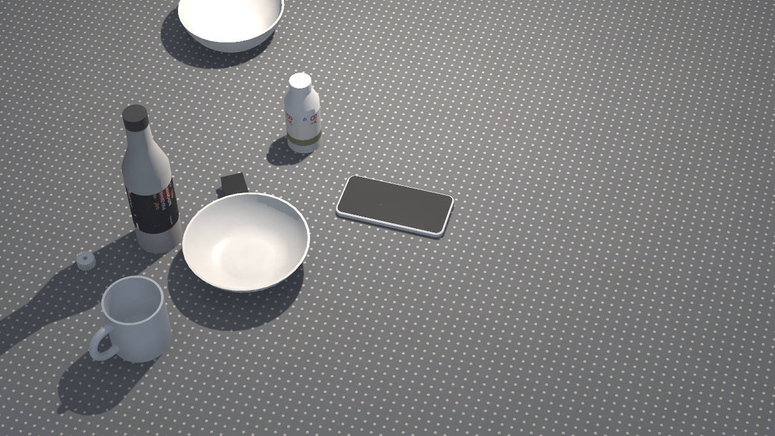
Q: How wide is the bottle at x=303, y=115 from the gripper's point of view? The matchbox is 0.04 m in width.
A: Roughly 0.05 m.
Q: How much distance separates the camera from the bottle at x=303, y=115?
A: Roughly 1.87 m.
